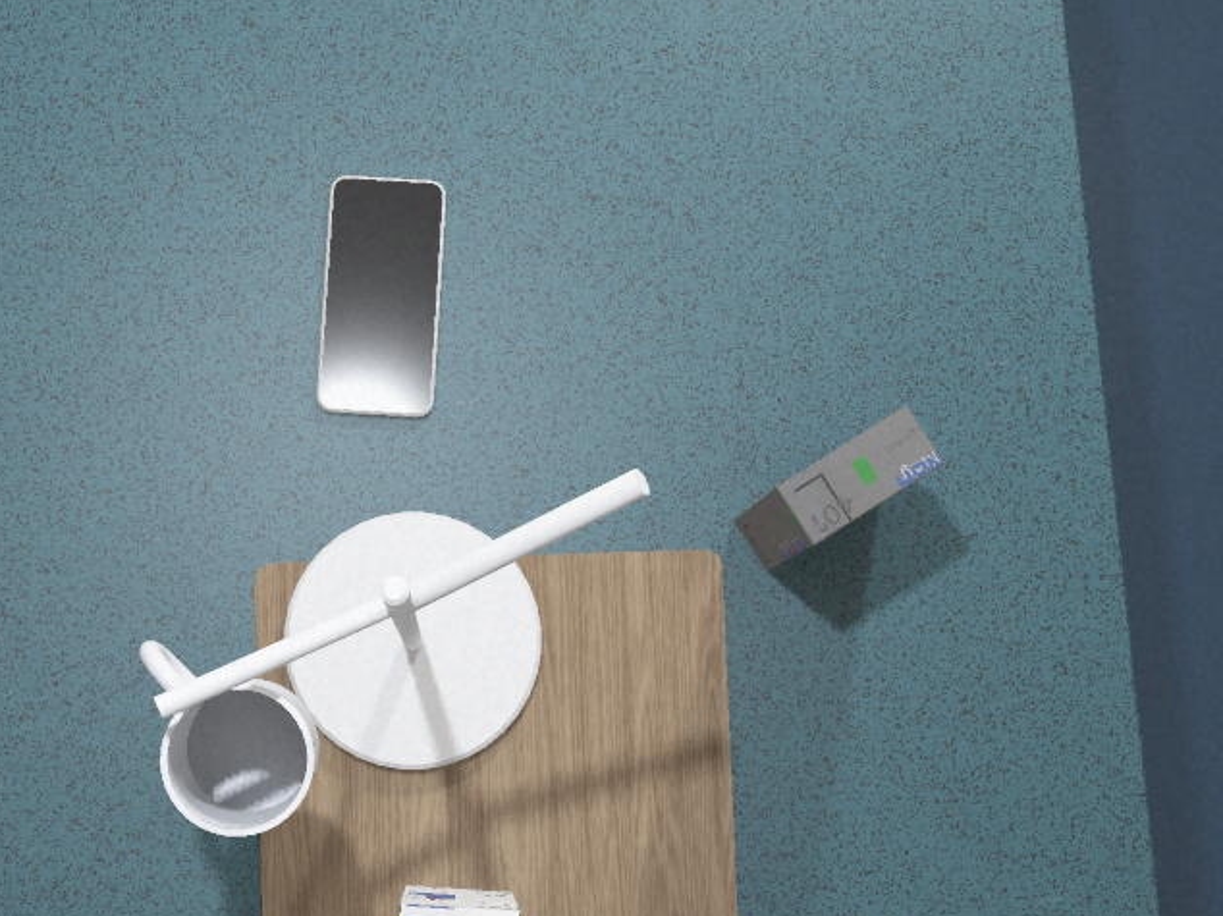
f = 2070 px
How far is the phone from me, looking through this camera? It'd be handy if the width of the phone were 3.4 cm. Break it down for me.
Real span ≈ 7.2 cm
Edges: (325, 293), (438, 300)
Apparent span = √((438 − 325)² + (300 − 293)²) = 113 px
Depth = focal length × real span / apparent span = 2070 × 7.2 / 113 = 131.9 cm
